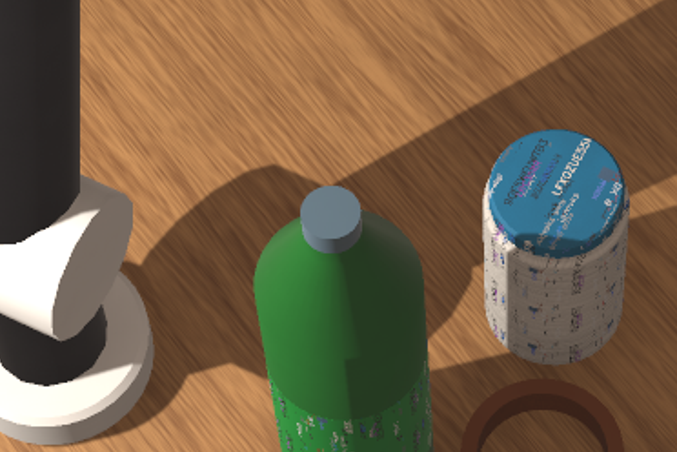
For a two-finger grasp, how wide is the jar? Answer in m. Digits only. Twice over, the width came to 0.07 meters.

0.07

